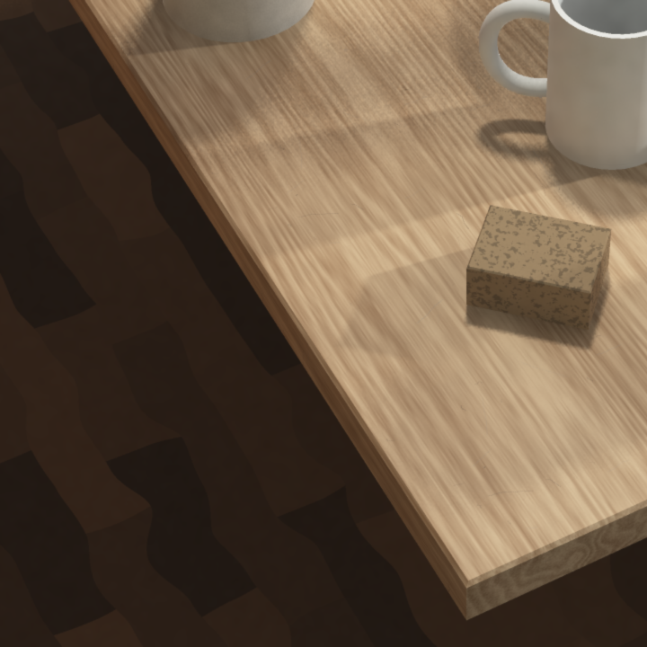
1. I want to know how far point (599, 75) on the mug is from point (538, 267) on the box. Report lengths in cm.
About 10.8 centimetres apart.
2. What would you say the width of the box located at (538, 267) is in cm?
Probably around 6.5 centimetres.
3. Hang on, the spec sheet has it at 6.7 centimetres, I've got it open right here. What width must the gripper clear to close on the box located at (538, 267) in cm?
That's given as 6.7 centimetres.
